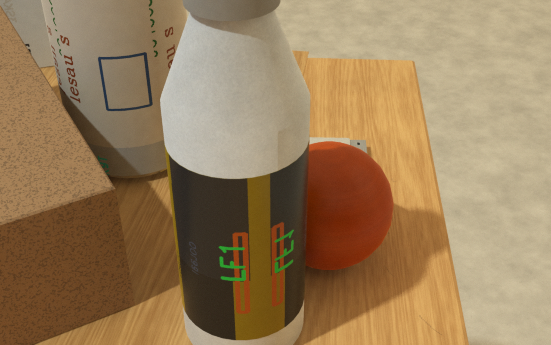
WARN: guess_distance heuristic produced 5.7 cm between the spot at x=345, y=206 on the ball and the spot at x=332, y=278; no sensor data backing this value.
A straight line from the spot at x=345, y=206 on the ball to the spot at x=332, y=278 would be 4.6 cm long.
